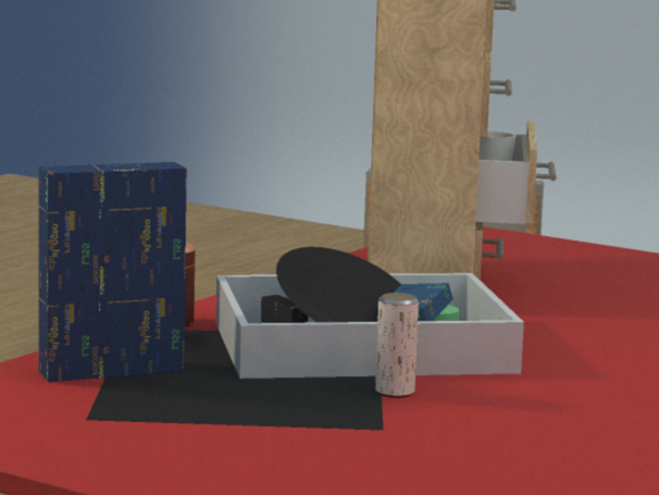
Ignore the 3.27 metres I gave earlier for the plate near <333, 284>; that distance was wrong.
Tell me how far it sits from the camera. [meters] Close to 2.76 metres.
